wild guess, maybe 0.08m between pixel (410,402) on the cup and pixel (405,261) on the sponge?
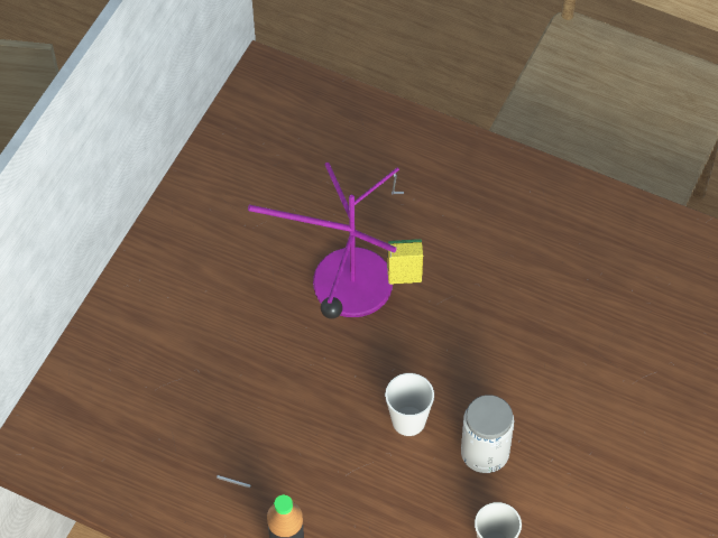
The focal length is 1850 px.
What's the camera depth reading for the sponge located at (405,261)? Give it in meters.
Approximately 3.35m.
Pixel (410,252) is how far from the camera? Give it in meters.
Approximately 3.34m.
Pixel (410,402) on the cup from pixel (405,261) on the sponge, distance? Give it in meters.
Approximately 0.26m.
